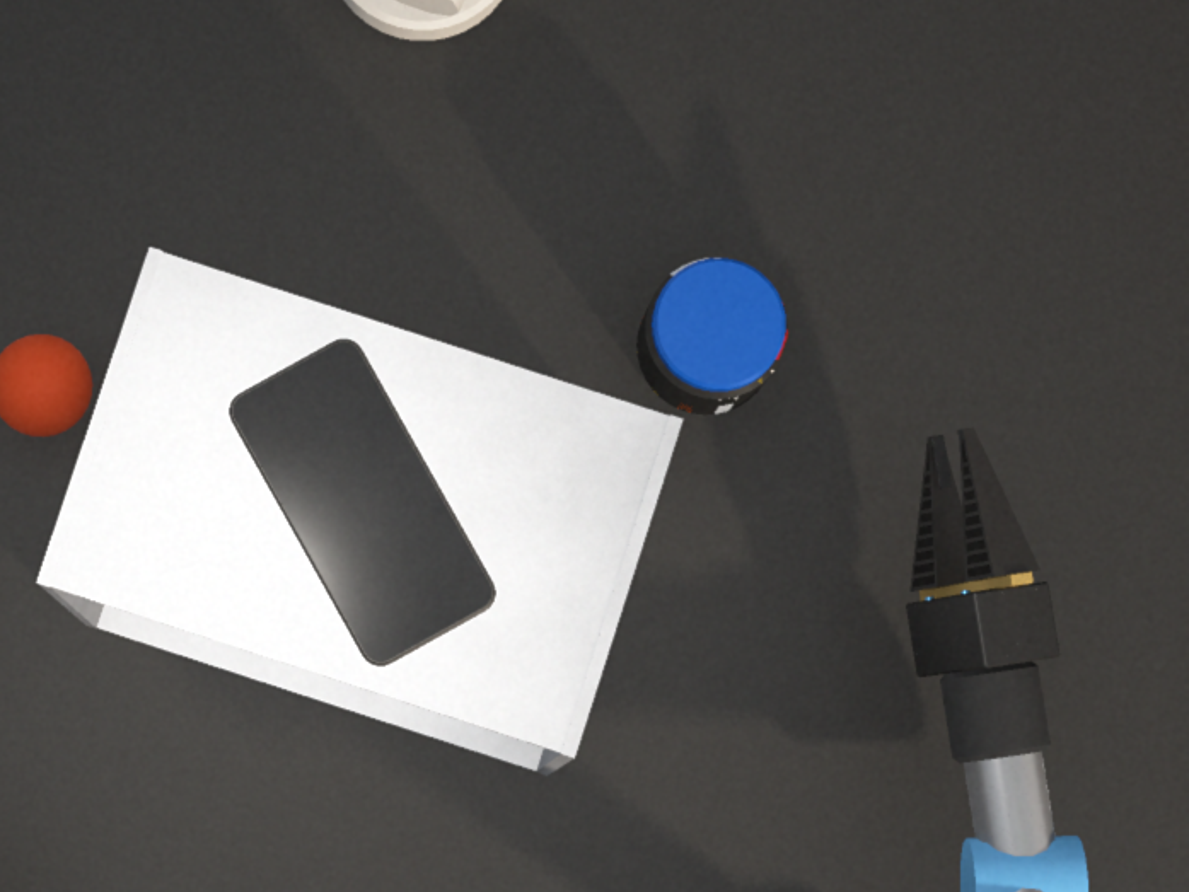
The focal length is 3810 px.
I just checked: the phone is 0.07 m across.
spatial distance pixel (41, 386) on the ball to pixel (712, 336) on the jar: 0.36 m
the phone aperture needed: 0.07 m
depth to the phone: 1.8 m
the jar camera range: 2.02 m
